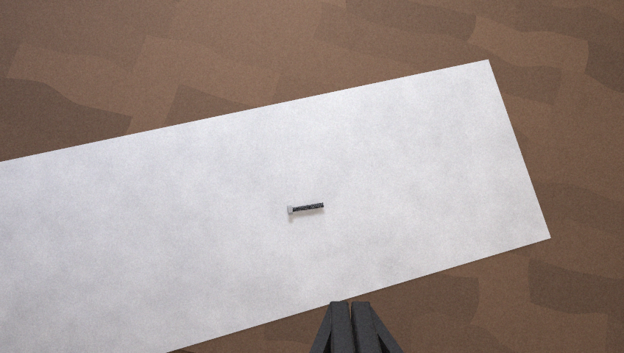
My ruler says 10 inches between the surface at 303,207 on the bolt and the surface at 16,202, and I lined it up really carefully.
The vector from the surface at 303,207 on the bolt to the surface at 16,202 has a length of 10 inches.
